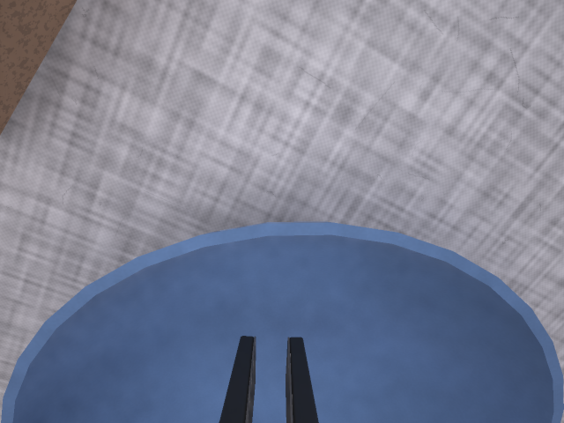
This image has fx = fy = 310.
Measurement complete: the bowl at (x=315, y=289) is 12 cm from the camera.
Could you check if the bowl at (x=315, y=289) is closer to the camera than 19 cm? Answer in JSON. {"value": true}
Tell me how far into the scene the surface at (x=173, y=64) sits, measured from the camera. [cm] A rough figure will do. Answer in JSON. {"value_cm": 9}
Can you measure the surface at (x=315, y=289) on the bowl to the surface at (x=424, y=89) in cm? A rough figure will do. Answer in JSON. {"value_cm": 8}
